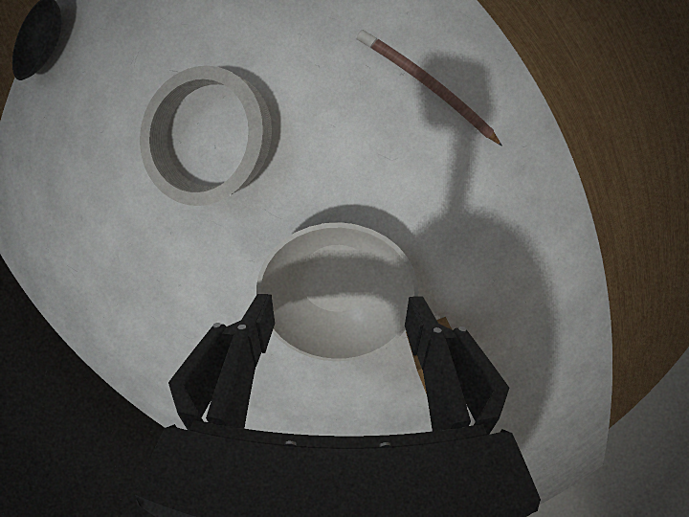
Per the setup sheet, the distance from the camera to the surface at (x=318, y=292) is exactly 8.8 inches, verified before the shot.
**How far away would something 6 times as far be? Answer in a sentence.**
It works out to 52.8 inches.

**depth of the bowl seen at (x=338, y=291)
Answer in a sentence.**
The depth of the bowl seen at (x=338, y=291) is 8.8 inches.

